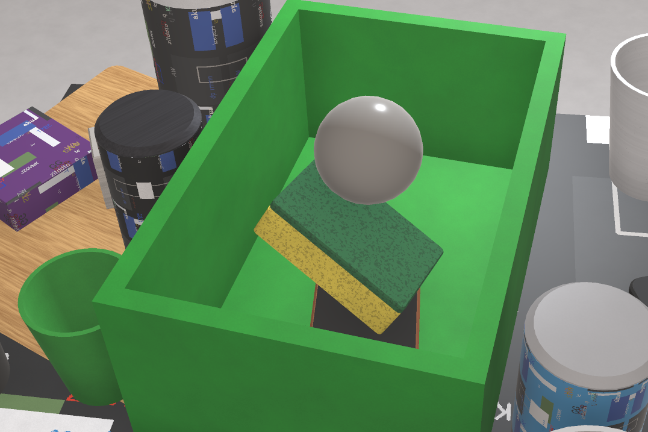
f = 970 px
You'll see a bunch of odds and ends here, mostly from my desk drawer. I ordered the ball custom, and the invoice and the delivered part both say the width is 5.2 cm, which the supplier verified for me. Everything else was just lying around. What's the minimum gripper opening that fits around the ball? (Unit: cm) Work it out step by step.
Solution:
Real span: about 5.2 cm (as stated)
There's nothing to calculate: the width is 5.2 cm.
